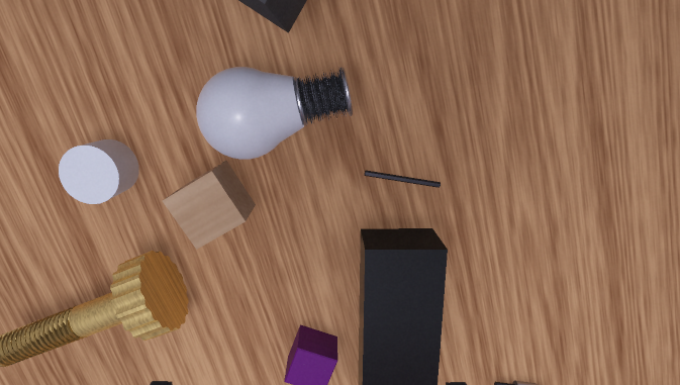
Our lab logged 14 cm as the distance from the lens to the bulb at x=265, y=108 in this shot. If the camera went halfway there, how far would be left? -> 7 cm
